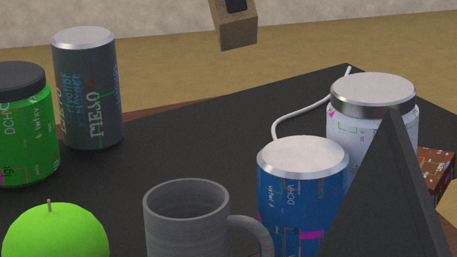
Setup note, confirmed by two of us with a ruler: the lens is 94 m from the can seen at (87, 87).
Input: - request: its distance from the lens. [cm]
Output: Roughly 94 centimetres. The 94 m figure must have the wrong number or unit.
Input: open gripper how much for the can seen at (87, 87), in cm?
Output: 6 centimetres
